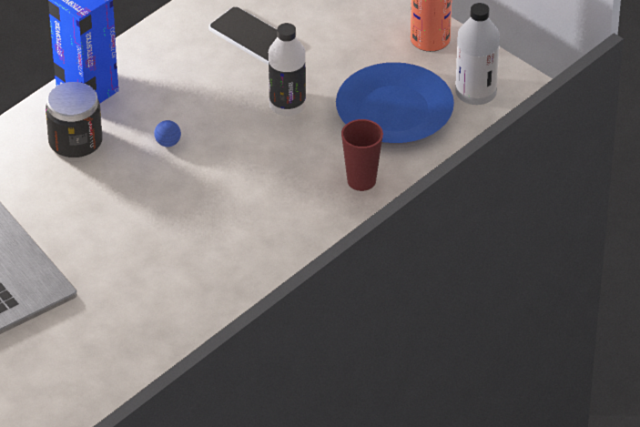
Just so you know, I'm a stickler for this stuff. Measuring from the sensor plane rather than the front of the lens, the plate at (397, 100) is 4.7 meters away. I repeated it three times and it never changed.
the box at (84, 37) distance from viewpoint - 4.6 meters
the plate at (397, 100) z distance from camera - 4.7 meters
